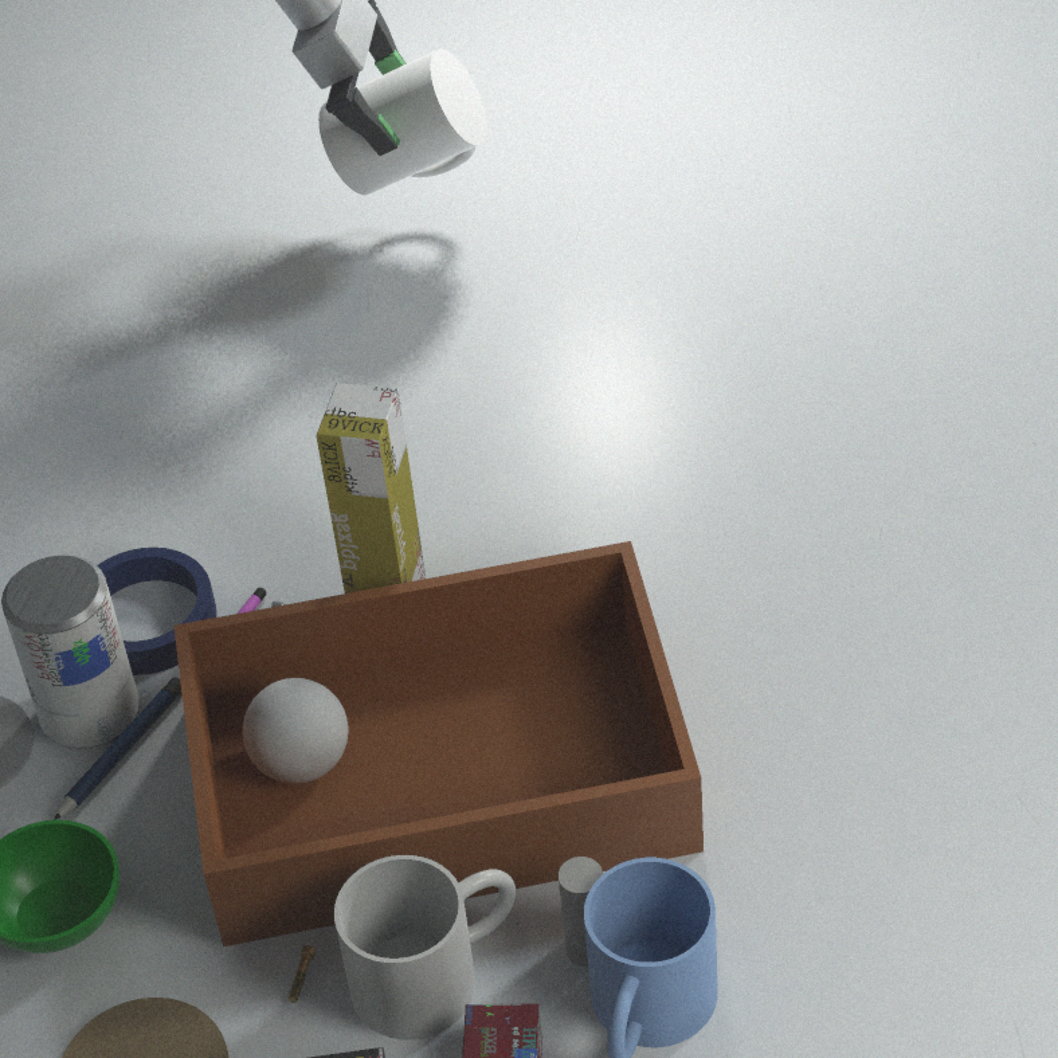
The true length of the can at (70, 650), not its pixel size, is 0.13 metres.
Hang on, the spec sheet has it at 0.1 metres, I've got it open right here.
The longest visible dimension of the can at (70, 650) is 0.1 metres.
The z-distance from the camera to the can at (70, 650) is 1.22 metres.
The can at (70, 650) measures 0.05 metres across.
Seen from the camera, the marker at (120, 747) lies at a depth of 1.27 metres.
